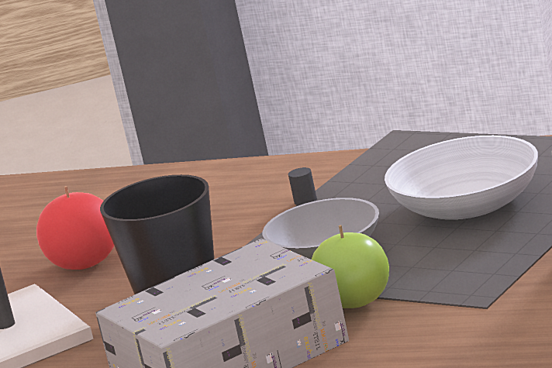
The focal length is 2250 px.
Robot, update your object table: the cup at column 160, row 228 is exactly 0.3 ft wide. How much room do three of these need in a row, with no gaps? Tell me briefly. That would be 0.9 ft.
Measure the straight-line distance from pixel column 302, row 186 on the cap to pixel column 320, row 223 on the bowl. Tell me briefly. It comes to 0.3 ft.
